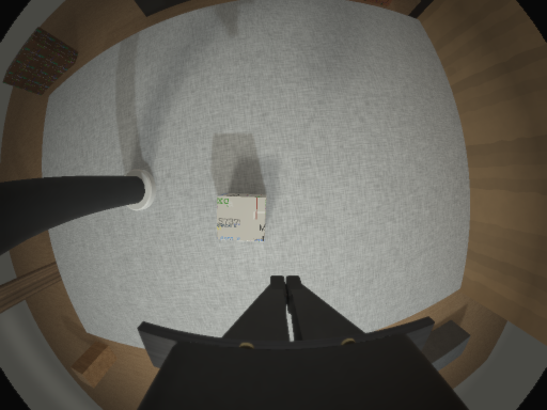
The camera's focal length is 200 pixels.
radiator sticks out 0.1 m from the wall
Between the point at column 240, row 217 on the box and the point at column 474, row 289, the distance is 0.75 m.
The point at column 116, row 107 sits 0.35 m from the camera.
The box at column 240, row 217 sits 0.3 m from the camera.
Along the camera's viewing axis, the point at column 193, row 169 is 0.37 m out.
